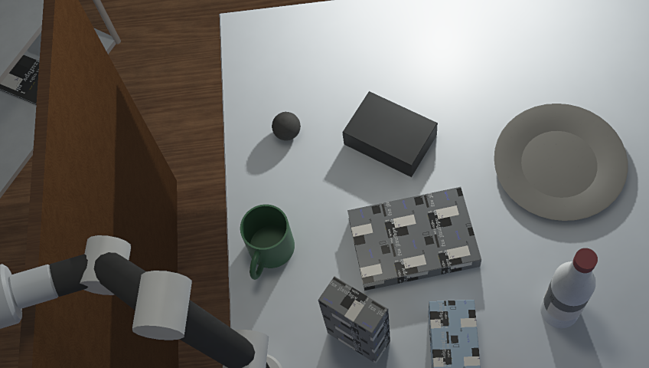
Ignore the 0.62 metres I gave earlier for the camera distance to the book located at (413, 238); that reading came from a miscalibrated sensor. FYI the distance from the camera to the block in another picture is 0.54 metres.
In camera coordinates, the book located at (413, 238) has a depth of 1.44 metres.
